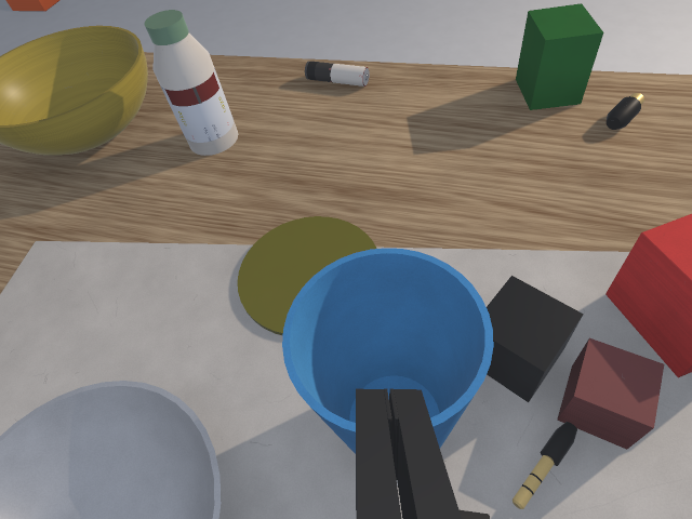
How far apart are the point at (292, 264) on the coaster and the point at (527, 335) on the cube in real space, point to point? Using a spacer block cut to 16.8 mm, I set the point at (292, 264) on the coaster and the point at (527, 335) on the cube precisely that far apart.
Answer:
I think there's been a mix-up: it looks like 16.8 cm, not 16.8 mm.
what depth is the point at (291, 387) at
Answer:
28.7 cm
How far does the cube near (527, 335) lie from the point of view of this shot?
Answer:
24.4 cm
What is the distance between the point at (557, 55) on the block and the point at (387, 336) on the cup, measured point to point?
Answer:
28.7 cm
